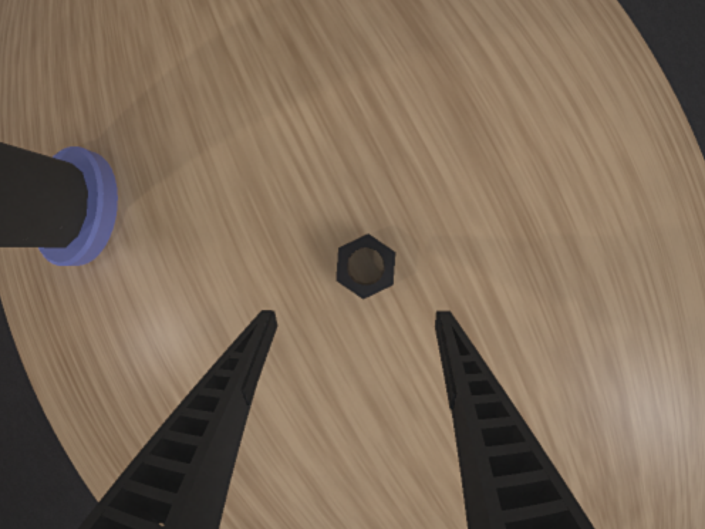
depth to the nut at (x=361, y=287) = 201 millimetres
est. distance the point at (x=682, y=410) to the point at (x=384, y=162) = 338 millimetres
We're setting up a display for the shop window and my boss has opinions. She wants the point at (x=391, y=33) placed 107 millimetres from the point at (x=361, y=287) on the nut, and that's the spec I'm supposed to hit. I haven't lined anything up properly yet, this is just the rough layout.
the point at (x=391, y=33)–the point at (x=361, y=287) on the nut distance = 172 millimetres
